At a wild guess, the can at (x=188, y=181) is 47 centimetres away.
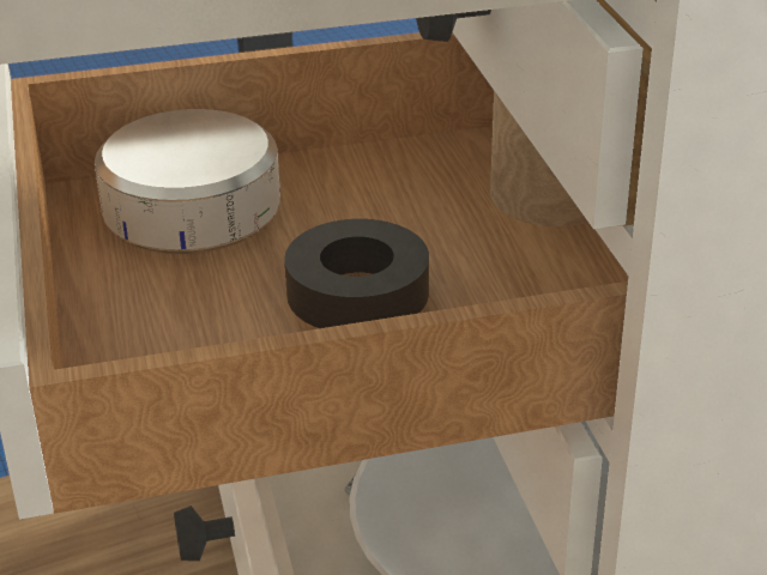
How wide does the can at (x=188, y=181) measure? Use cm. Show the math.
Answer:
Distance ≈ 64.2 cm
Edges: (98, 187), (278, 175)
Apparent size = √((278 − 98)² + (187 − 175)²) = 180 px
Focal length ≈ 1390 px
Physical size = distance × apparent size ÷ focal length = 64.2 × 180 ÷ 1390 = 8.3 cm
